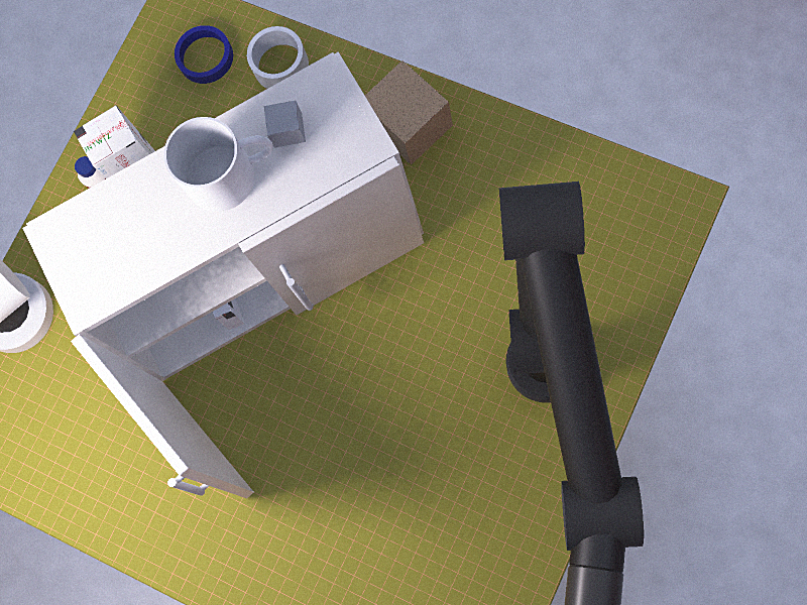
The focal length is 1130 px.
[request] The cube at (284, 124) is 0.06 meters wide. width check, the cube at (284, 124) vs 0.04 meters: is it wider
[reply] yes
